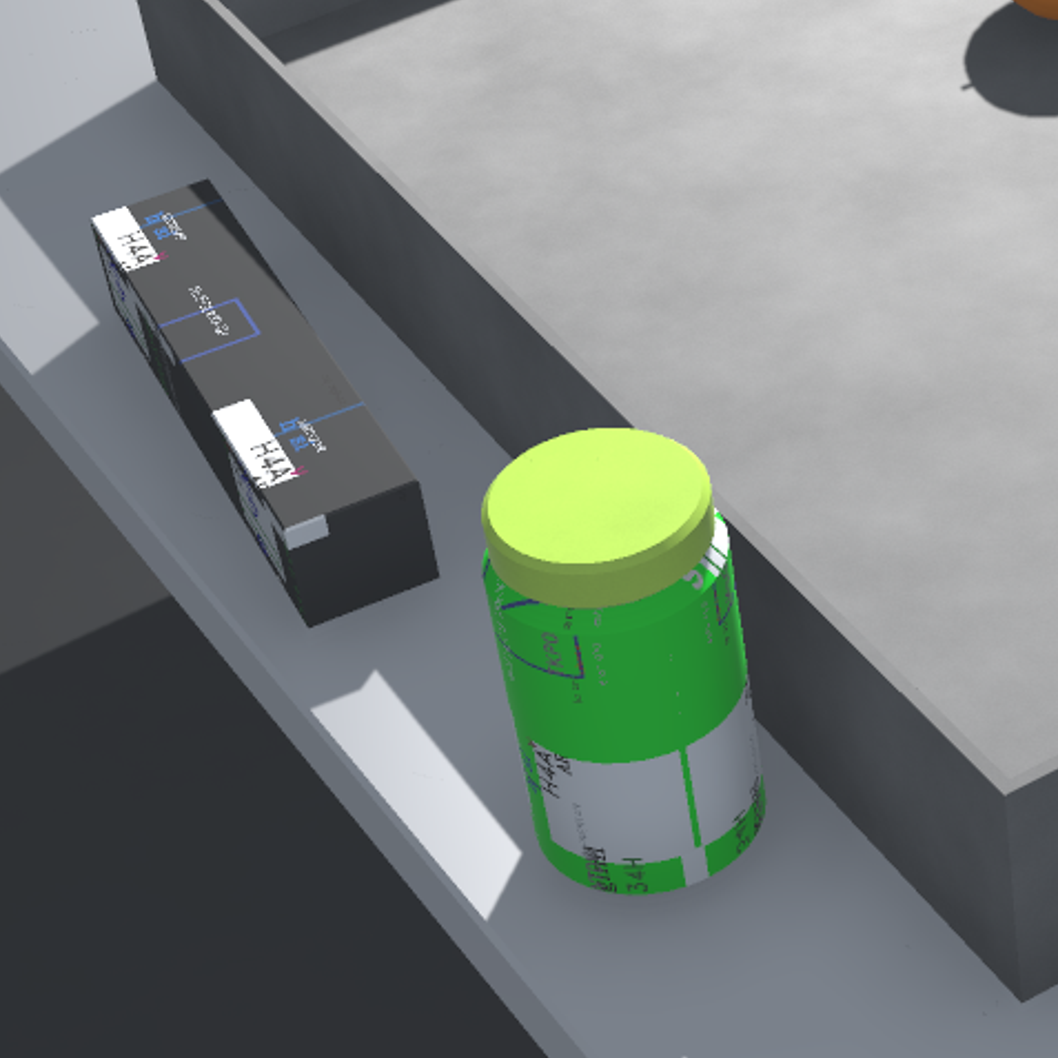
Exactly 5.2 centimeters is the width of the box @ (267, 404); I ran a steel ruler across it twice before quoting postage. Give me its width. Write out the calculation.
True size = 5.2 cm (given)
There's nothing to calculate: the width is 5.2 cm.
